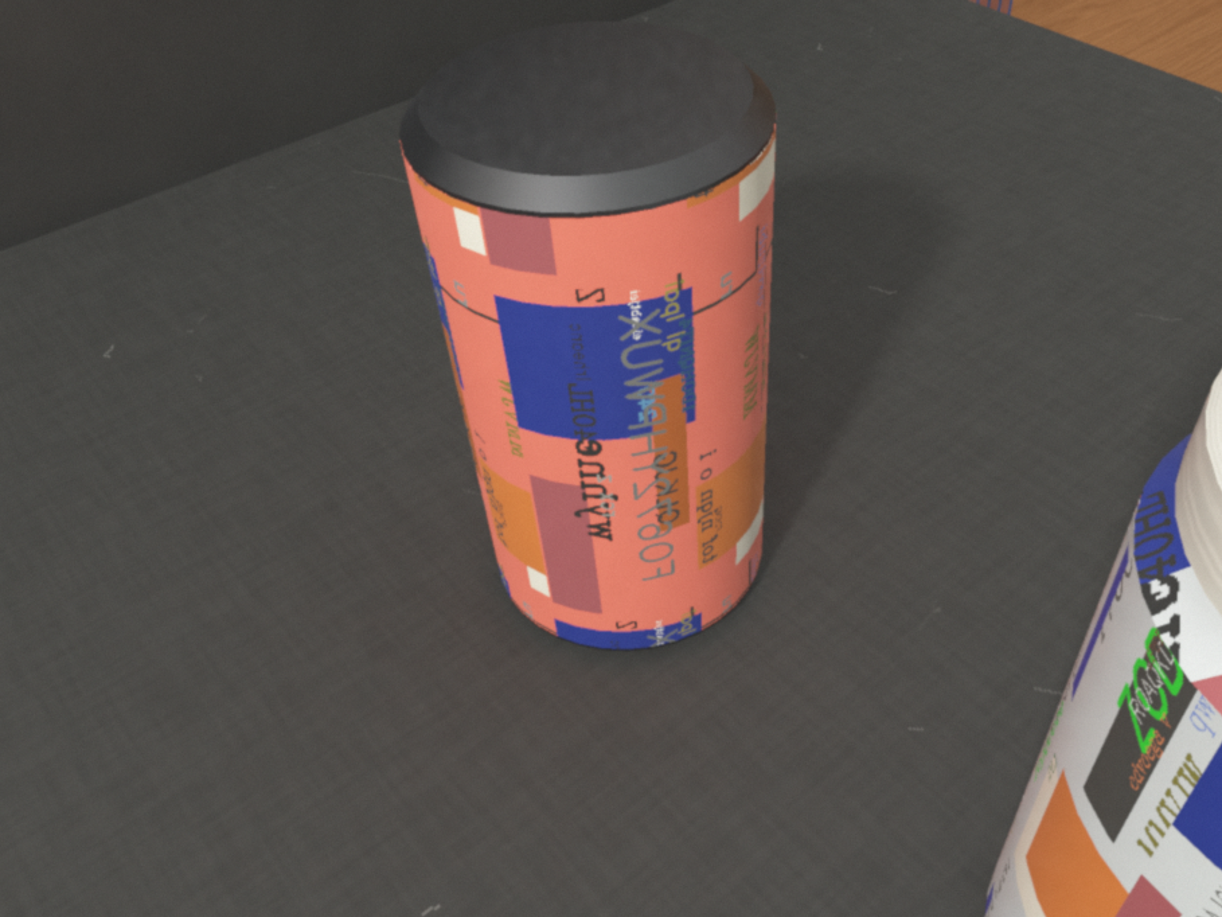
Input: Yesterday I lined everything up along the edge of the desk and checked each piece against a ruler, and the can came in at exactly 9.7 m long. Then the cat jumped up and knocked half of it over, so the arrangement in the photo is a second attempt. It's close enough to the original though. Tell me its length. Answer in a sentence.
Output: Roughly 0.131 m. The 9.7 m figure must have the wrong number or unit.
